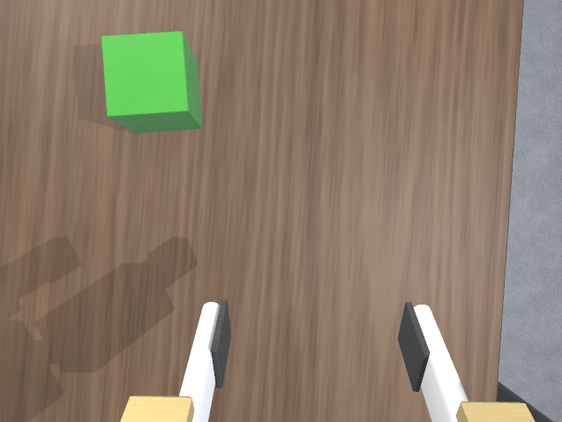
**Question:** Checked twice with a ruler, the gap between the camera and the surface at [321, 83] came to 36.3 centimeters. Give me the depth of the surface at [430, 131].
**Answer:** ~36.5 centimeters.

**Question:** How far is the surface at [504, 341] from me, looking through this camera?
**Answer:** ~132.4 centimeters.

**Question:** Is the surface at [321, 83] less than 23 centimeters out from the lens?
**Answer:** Nope.

